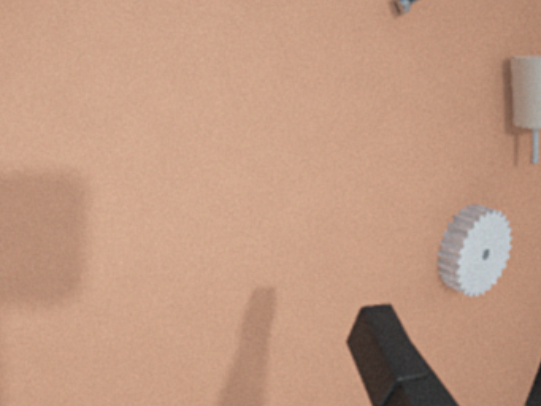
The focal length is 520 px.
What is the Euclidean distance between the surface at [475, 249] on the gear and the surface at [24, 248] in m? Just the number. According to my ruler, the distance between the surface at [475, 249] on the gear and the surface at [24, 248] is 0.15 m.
0.15

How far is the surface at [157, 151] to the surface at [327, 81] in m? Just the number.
0.054

